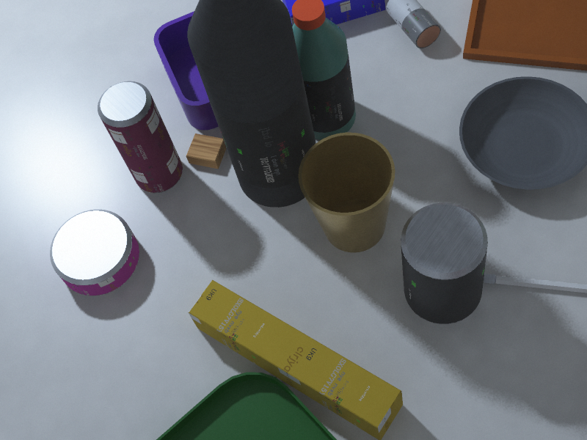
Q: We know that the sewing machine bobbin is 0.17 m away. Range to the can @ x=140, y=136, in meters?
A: The camera is 0.889 m from the can @ x=140, y=136.
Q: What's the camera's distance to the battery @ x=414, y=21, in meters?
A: Somewhere near 1.008 m.
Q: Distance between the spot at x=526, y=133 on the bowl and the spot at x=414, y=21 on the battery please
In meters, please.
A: They're about 0.175 m apart.
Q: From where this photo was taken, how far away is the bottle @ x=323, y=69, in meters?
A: 0.882 m, roughly.
